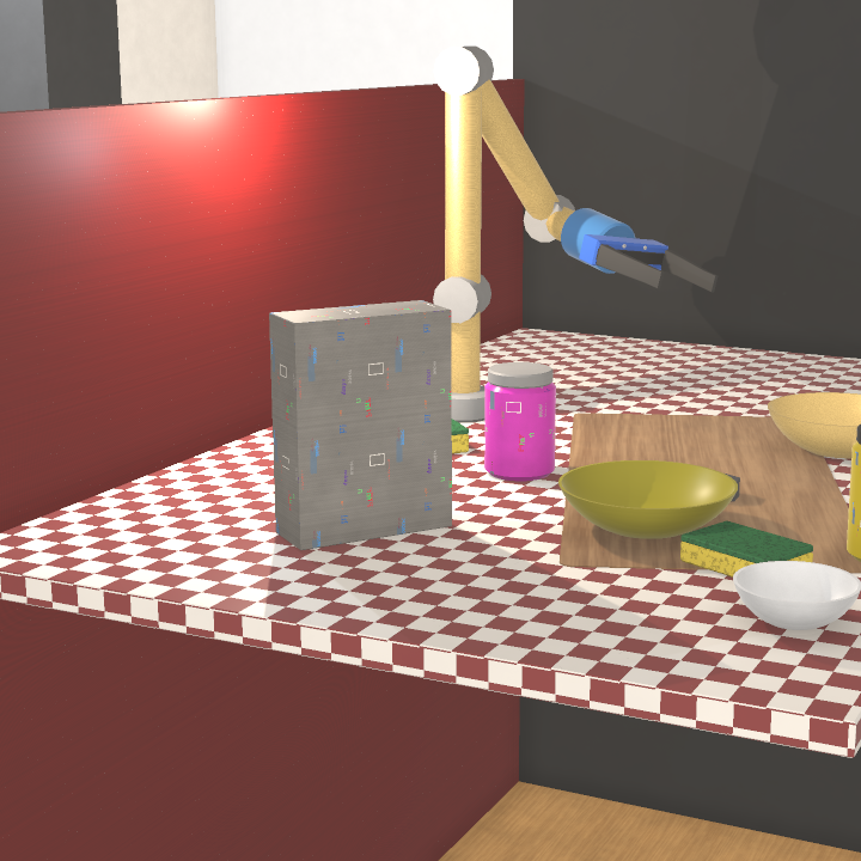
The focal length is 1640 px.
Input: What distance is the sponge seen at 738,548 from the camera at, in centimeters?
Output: 148 cm.
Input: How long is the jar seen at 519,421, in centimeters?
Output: 13 cm.
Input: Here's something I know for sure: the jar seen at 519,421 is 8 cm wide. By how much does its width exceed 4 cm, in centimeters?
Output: 4 cm.
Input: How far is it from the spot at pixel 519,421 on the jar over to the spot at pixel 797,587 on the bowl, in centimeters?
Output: 47 cm.
